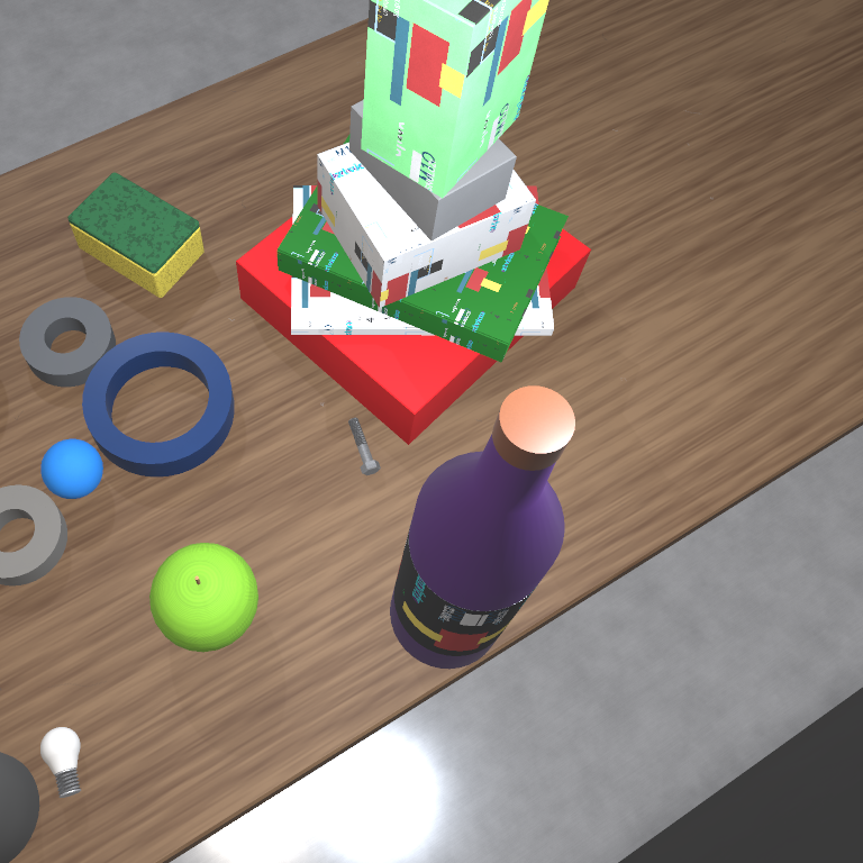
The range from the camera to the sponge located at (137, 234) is 72.9 centimetres.
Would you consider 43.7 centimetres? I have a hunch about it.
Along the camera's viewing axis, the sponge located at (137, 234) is 72.9 centimetres out.
